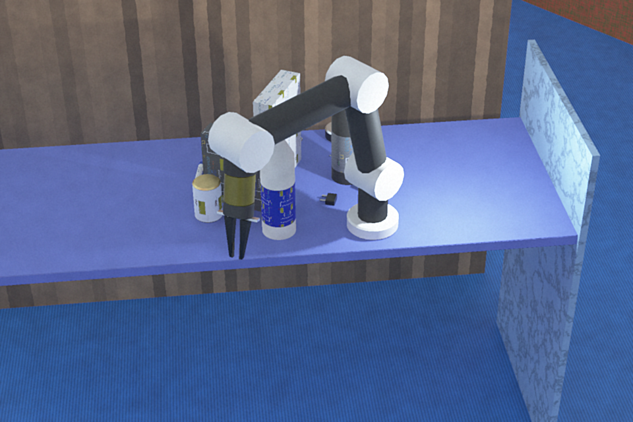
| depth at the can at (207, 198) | 3.02m. |
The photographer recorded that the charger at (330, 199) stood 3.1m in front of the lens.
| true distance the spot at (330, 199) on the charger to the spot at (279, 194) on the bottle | 0.23m. |
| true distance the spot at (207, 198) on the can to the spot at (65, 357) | 1.12m. |
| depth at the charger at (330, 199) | 3.1m. |
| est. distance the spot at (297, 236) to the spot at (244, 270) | 1.08m. |
